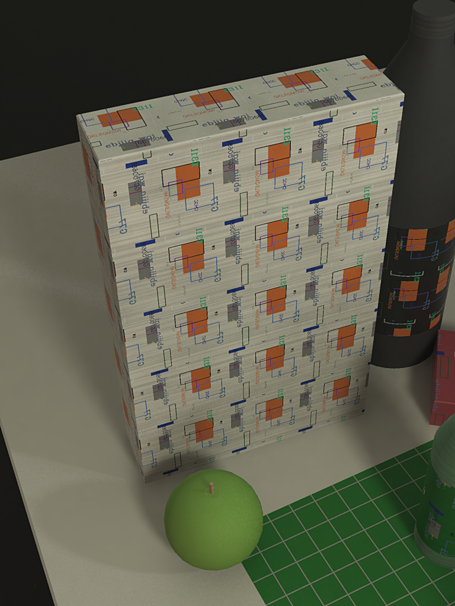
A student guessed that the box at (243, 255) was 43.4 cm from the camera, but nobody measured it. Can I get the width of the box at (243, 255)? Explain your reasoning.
Depth ≈ 61.3 cm
Edge pixels: (104, 293), (384, 248)
Size in pixels = √((384 - 104)² + (293 - 248)²) = 284 px
Focal length ≈ 890 px
Real size = depth · size in pixels / focal length = 61.3 · 284 / 890 = 19.6 cm
